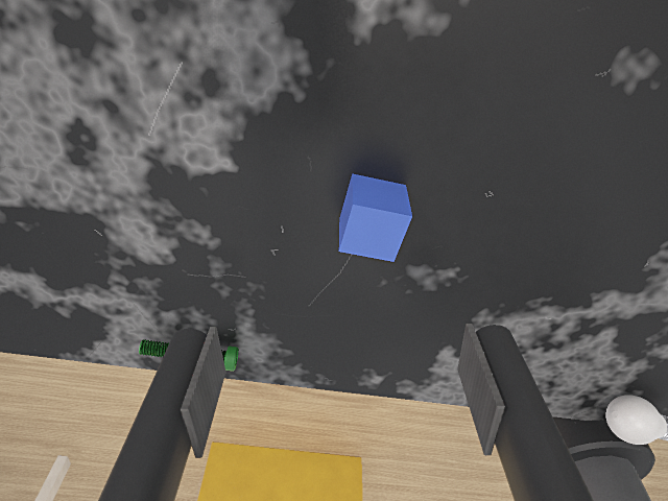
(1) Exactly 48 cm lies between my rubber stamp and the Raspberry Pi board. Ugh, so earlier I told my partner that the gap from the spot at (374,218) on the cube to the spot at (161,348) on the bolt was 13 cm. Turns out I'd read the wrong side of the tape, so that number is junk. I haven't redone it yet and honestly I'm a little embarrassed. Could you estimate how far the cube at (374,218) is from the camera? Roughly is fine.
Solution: 19 cm
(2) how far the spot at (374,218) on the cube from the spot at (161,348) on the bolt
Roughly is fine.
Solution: 17 cm
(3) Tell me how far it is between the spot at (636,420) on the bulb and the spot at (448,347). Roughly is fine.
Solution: 14 cm
